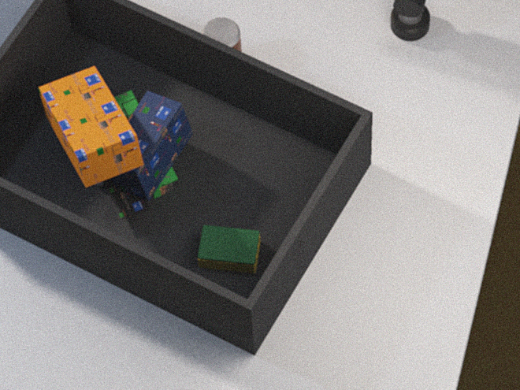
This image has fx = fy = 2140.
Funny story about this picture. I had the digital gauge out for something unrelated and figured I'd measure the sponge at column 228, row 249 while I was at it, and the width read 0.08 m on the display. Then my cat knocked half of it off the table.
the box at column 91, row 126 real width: 0.09 m.
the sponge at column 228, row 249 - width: 0.08 m.
